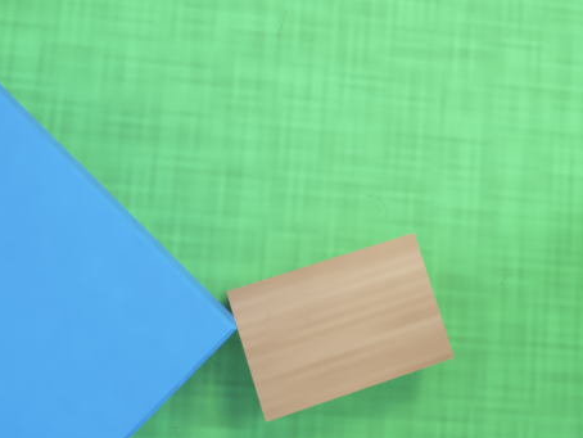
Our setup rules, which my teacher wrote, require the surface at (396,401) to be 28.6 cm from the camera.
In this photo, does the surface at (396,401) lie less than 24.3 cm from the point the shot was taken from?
Yes
